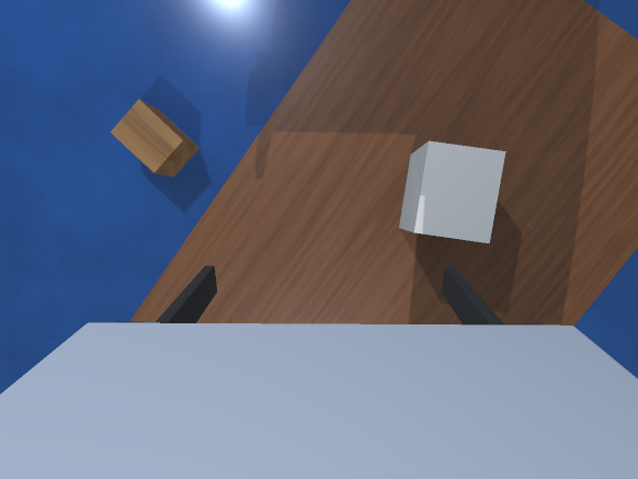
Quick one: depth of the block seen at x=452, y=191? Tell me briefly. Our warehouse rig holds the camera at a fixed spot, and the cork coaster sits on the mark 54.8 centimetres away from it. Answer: Maybe 17 centimetres.
